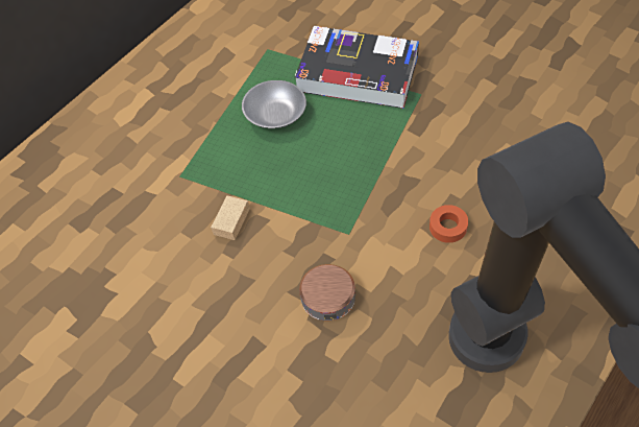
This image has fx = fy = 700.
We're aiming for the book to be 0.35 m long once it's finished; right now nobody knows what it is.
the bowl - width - 0.113 m
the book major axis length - 0.21 m
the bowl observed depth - 1.283 m
